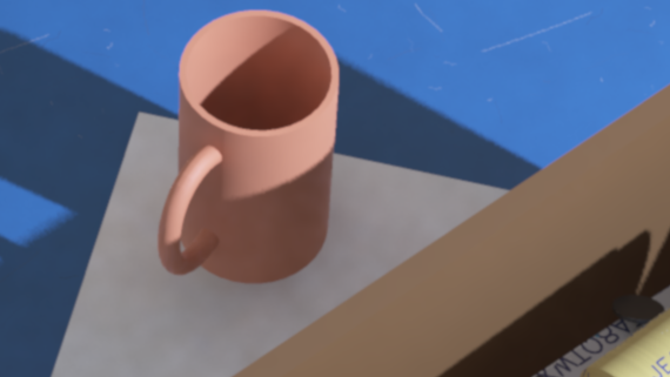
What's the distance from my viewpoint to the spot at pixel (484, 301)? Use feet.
about 5.2 ft
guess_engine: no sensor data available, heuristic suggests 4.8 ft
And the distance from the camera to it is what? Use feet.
about 5.2 ft
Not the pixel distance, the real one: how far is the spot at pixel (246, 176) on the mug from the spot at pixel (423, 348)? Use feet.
about 0.5 ft
